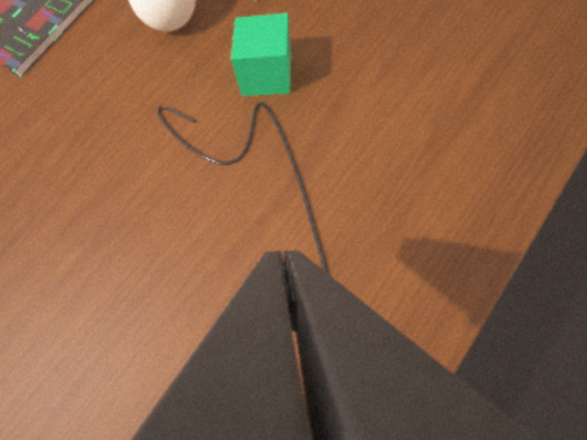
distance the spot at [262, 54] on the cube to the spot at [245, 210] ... 13 cm
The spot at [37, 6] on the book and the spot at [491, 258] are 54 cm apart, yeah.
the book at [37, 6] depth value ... 34 cm
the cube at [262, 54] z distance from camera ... 25 cm
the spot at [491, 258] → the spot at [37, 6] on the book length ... 54 cm
